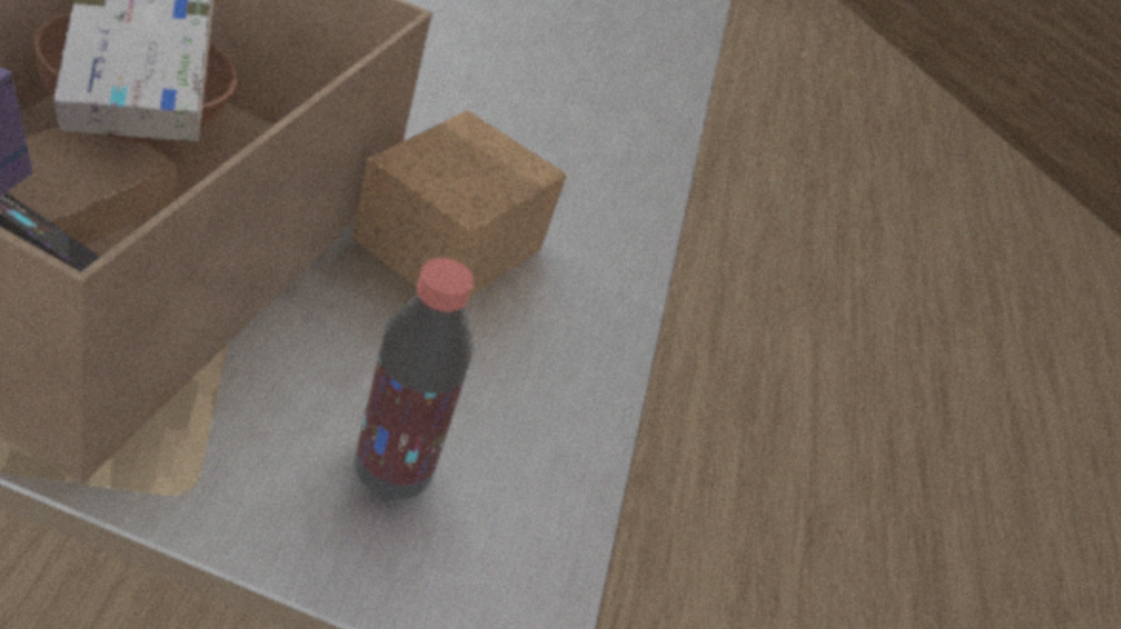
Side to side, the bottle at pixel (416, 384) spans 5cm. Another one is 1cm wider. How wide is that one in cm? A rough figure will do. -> That comes to 6cm.
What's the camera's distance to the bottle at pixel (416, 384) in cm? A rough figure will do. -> Measured from the camera, the bottle at pixel (416, 384) is 61cm away.
